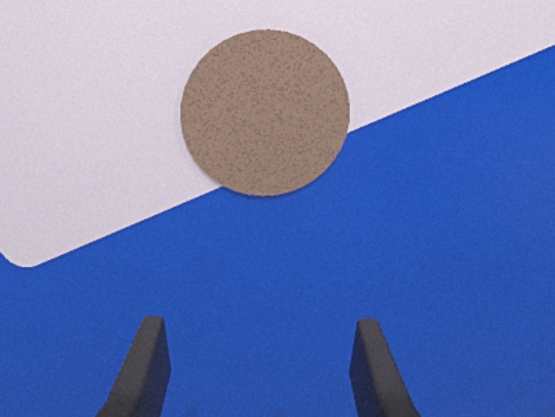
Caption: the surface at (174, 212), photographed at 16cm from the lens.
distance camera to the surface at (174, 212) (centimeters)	16
